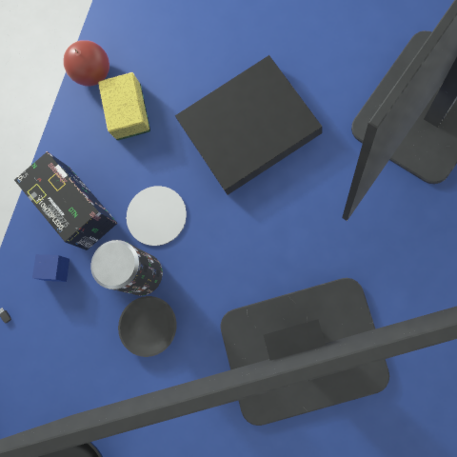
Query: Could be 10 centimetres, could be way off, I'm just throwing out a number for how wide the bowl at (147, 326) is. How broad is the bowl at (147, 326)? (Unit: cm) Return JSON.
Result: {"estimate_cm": 8.6}
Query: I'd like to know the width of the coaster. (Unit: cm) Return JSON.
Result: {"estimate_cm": 9.5}
